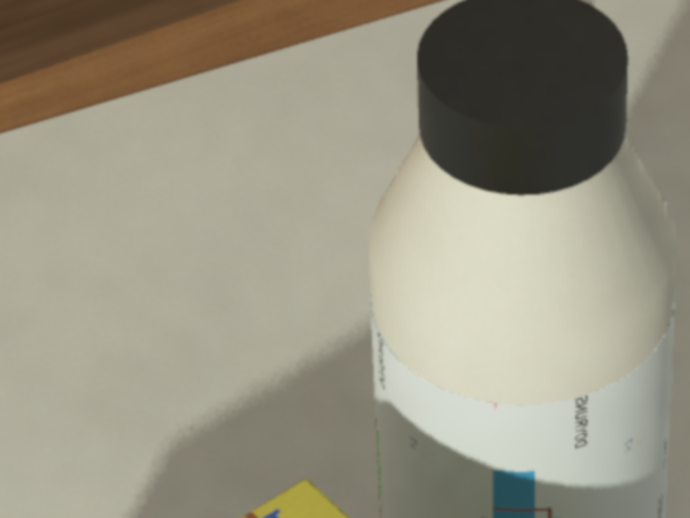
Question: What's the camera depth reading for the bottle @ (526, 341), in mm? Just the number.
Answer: 504

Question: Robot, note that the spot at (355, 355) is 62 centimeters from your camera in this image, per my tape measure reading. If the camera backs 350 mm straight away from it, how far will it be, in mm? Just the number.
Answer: 970

